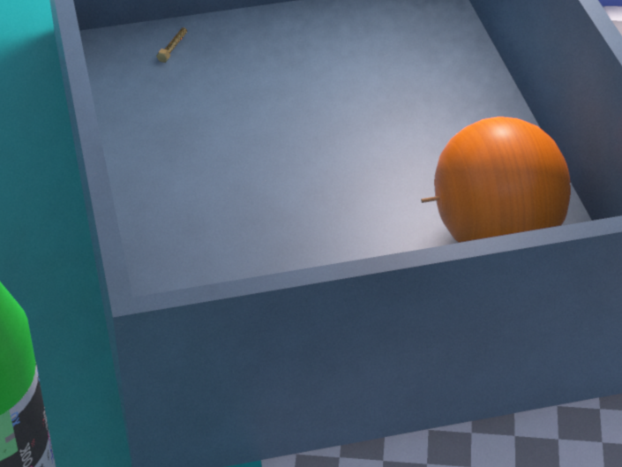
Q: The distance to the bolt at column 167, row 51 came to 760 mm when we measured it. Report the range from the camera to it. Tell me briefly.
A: Depth: 760 mm.
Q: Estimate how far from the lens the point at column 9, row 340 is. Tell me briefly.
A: 471 mm from the camera.
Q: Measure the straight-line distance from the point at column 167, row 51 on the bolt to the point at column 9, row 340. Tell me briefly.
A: 317 mm
